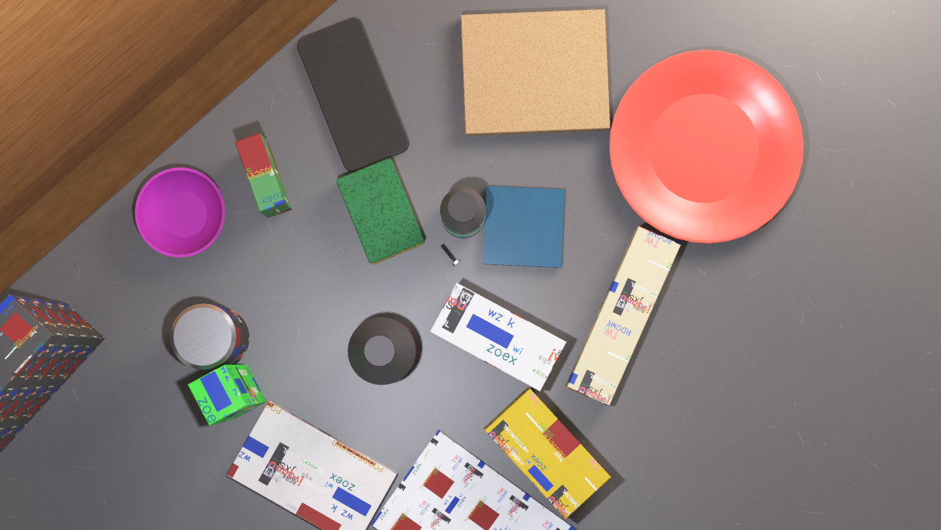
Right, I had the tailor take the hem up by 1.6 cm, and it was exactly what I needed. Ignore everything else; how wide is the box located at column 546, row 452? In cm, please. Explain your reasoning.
Distance ≈ 187.0 cm
Endpoints: (524, 473), (569, 432)
Size in pixels = √((569 − 524)² + (473 − 432)²) = 61 px
Focal length ≈ 1840 px
True size = distance × size in pixels ÷ focal length = 187.0 × 61 ÷ 1840 = 6.2 cm
